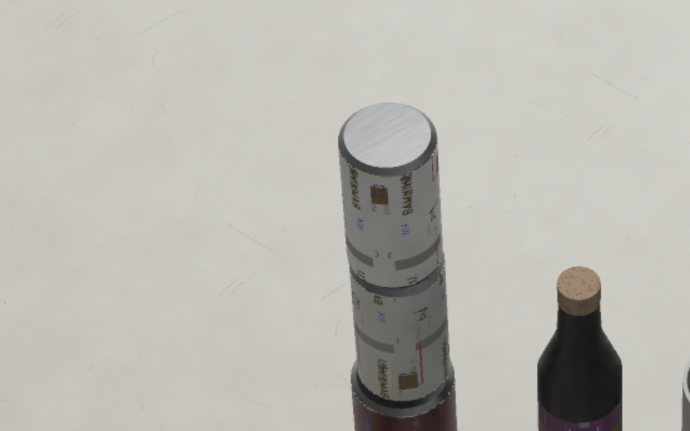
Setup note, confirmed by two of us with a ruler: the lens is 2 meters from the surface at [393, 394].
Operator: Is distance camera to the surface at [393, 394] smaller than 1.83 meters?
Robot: No
